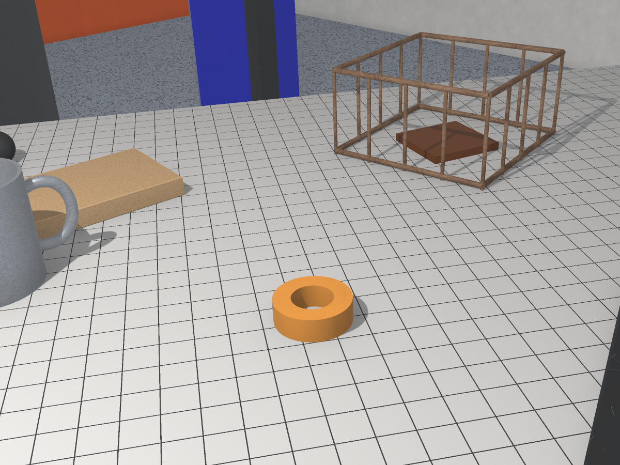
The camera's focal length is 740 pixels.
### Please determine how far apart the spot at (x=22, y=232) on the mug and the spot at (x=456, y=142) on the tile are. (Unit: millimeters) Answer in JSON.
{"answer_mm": 476}

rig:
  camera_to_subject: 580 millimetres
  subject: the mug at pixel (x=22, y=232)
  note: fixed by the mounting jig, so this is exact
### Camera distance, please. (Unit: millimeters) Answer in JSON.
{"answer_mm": 580}

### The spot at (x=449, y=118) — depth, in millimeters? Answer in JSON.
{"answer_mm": 928}

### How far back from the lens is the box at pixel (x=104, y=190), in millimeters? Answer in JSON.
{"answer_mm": 726}

